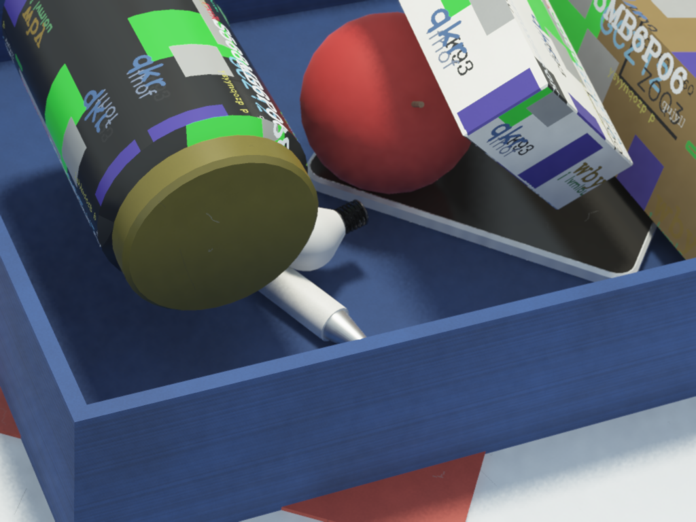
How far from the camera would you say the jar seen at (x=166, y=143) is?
65.6 cm
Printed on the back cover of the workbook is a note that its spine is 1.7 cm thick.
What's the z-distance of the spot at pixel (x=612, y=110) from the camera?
82.3 cm
